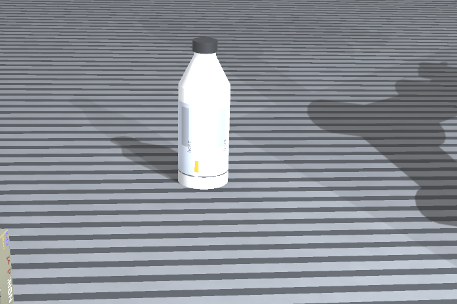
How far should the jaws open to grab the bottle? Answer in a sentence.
I'd estimate 6.1 centimetres.
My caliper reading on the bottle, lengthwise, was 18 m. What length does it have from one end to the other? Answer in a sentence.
That 18 m doesn't fit this picture. I'd estimate 18.1 centimetres.
